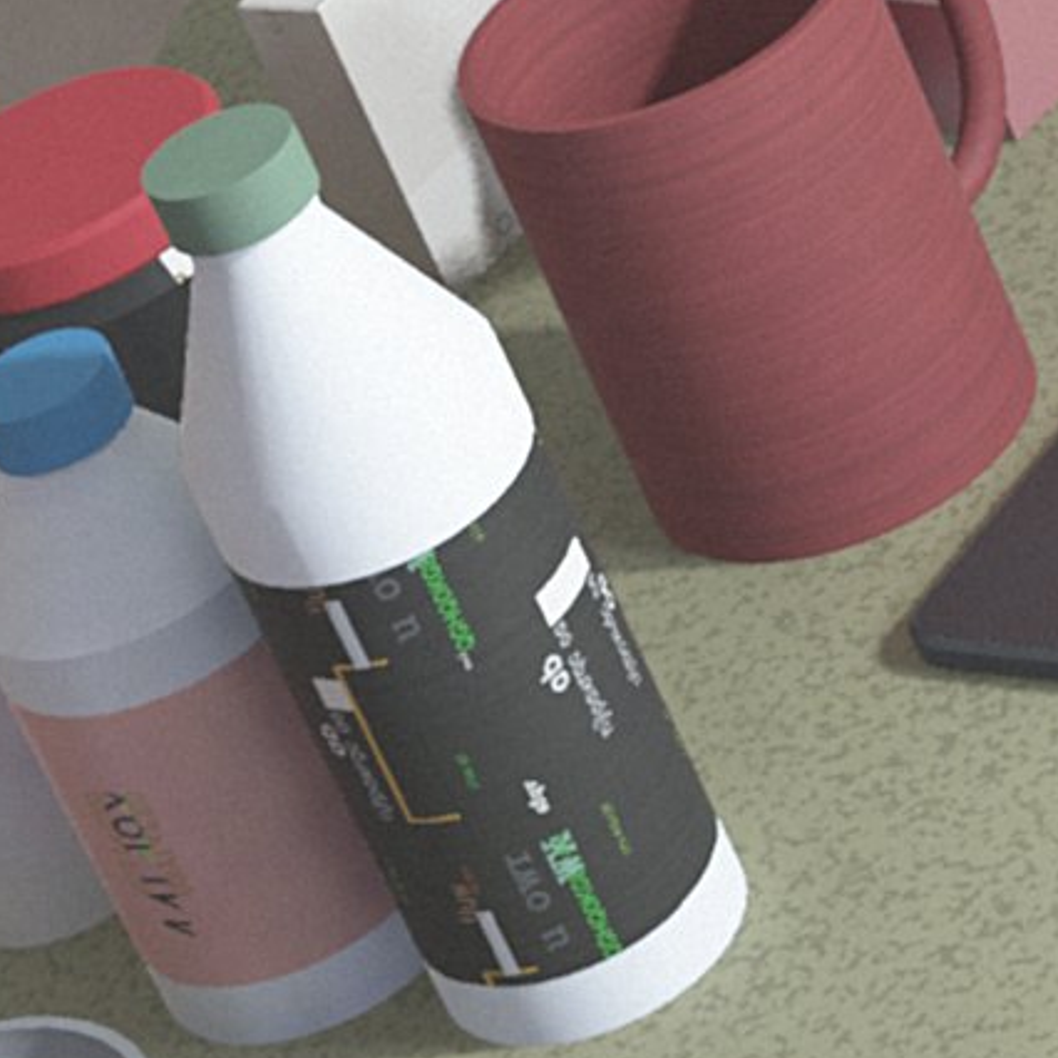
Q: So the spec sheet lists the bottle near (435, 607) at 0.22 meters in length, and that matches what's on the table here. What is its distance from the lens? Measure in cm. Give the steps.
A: Actual span = 22.0 cm (from the question)
Edges: (200, 120), (634, 1016)
Span in the image = √((634 − 200)² + (1016 − 120)²) = 996 px
Focal length ≈ 6490 px
Distance from the camera = focal length × actual span ÷ span in the image = 6490 × 22.0 ÷ 996 = 143.4 cm
